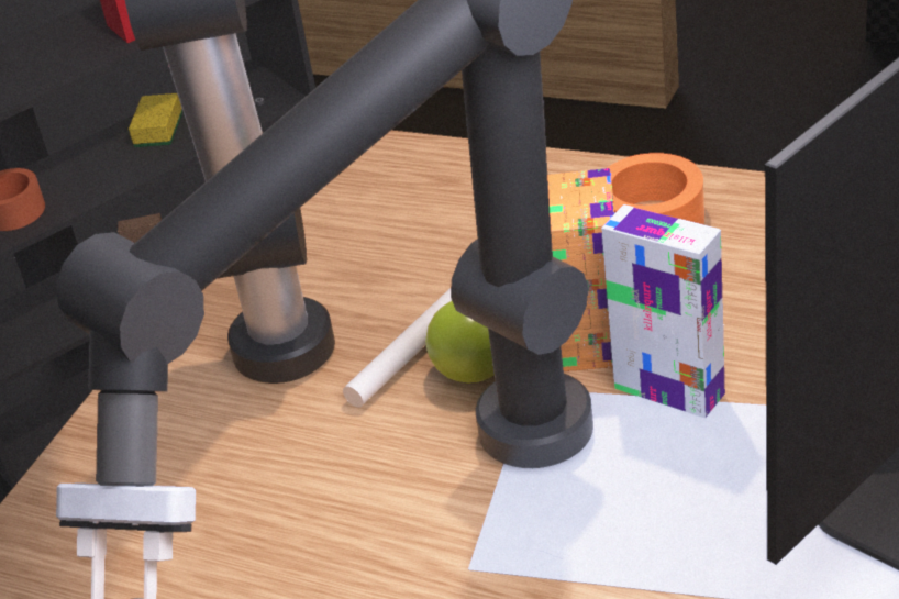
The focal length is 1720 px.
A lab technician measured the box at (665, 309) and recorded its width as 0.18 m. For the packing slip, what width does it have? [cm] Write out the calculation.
Real size ≈ 18.0 cm (from the question)
So the width is 18.0 cm.
